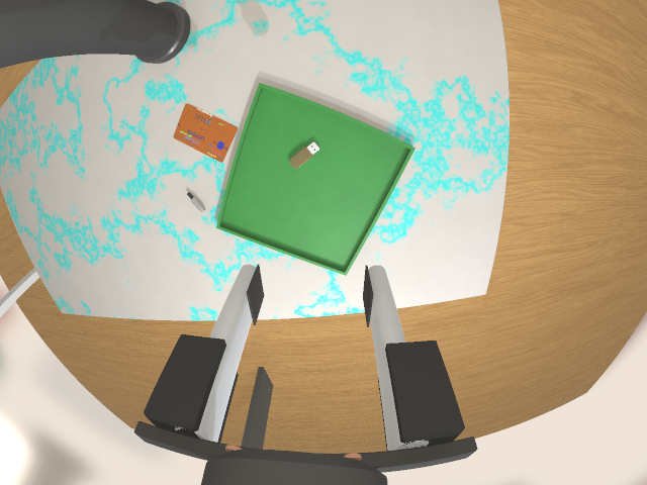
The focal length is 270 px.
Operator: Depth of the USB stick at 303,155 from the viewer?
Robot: Approximately 13 in
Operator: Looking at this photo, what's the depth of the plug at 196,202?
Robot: Approximately 14 in
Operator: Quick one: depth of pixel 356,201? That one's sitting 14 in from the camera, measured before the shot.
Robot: 14 in
